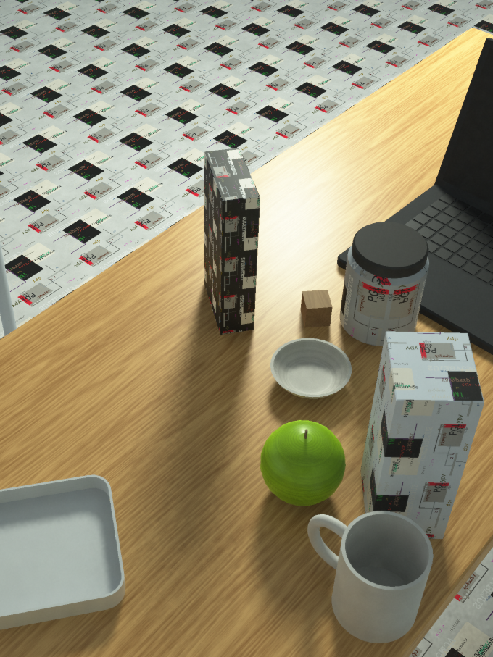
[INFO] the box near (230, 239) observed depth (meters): 0.92
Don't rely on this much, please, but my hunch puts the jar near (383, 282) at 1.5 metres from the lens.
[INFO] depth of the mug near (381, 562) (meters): 0.8
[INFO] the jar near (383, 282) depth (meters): 0.94
